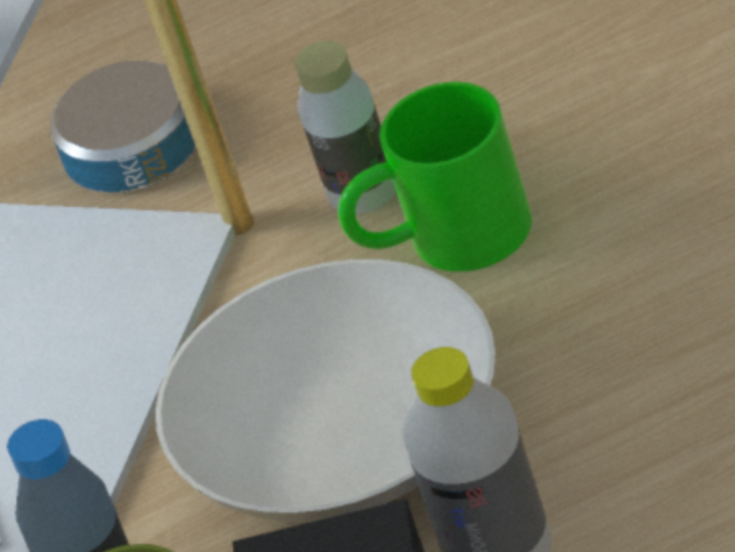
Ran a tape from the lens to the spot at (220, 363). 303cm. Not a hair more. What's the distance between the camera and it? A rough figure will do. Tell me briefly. It's 303cm away.
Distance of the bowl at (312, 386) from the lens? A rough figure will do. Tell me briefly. The camera is 303cm from the bowl at (312, 386).
